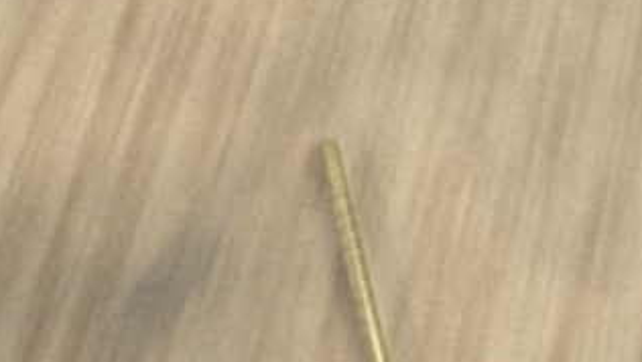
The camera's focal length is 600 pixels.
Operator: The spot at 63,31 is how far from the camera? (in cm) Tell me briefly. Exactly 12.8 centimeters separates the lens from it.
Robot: The spot at 63,31 sits 12.8 centimeters from the camera.
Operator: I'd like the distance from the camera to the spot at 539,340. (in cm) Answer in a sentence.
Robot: The range from the camera to the spot at 539,340 is 10.8 centimeters.
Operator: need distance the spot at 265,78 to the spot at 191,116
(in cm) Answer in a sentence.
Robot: The vector from the spot at 265,78 to the spot at 191,116 has a length of 1.6 centimeters.
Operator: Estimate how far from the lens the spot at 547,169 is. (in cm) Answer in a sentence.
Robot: The distance from the camera to the spot at 547,169 is 11.6 centimeters.
